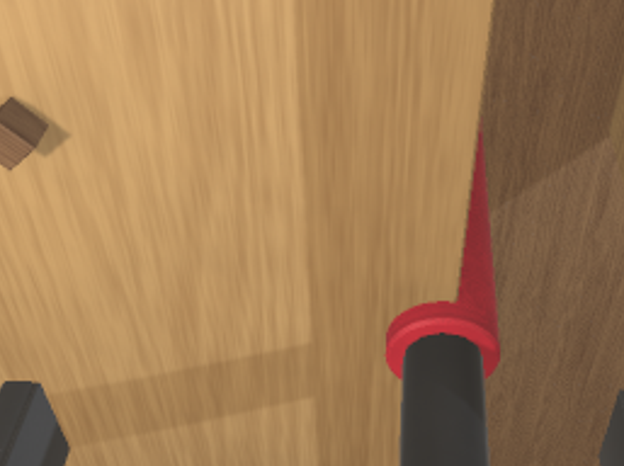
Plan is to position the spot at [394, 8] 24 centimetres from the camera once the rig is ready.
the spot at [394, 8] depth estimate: 46.6 centimetres
